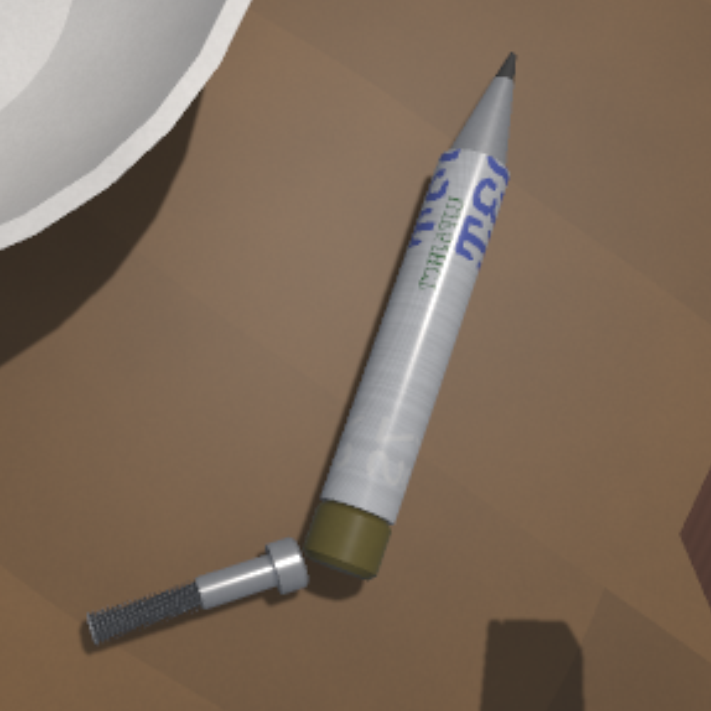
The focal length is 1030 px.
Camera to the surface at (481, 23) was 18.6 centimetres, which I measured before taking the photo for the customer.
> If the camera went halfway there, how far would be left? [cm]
9.3
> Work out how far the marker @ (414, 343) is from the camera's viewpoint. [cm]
15.9
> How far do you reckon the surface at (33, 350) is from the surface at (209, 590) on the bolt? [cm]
4.7
